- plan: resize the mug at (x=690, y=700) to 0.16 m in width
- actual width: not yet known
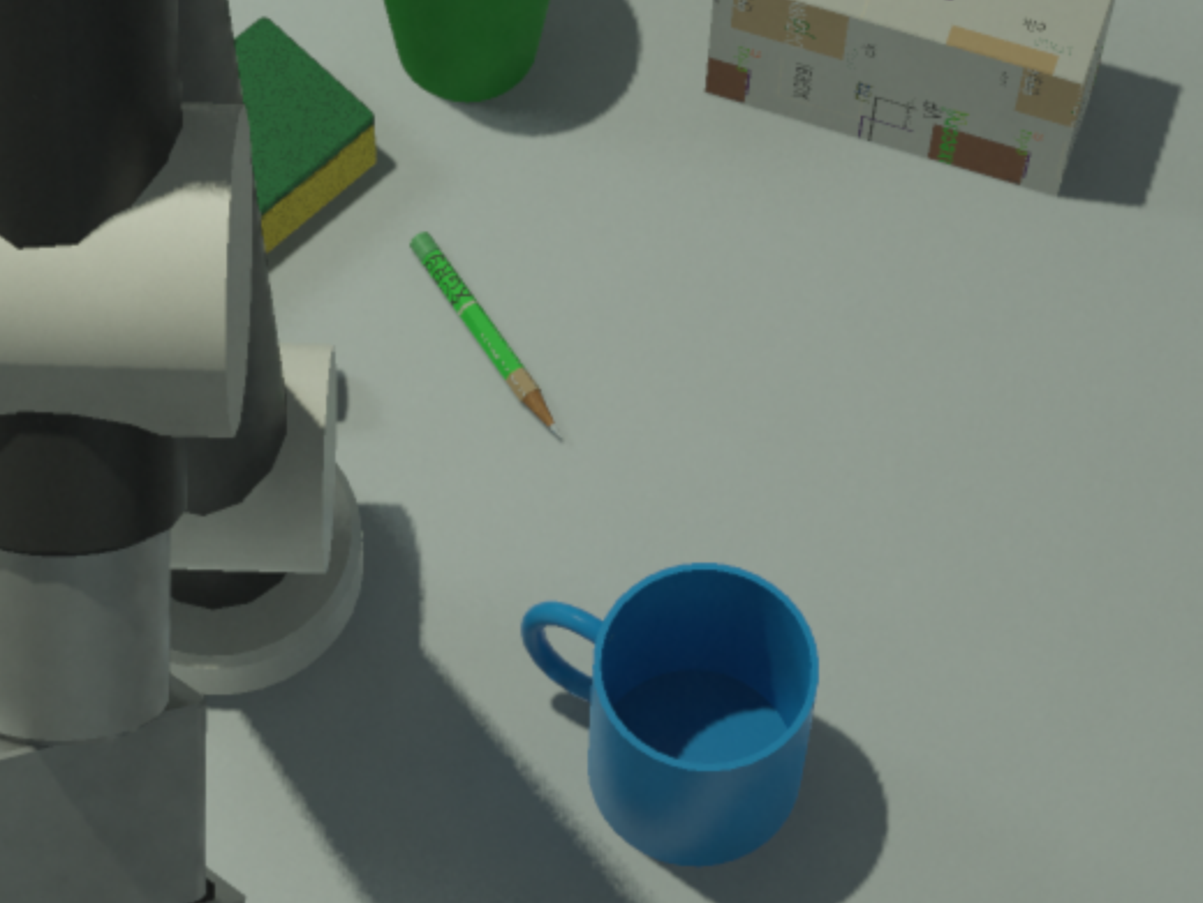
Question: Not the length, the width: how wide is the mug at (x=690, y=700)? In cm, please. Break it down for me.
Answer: Depth ≈ 163.3 cm
Opposite edges: (588, 753), (816, 649)
Span in the image = √((816 - 588)² + (753 - 649)²) = 251 px
Focal length ≈ 4180 px
Actual span = depth · span in the image / focal length = 163.3 · 251 / 4180 = 9.8 cm
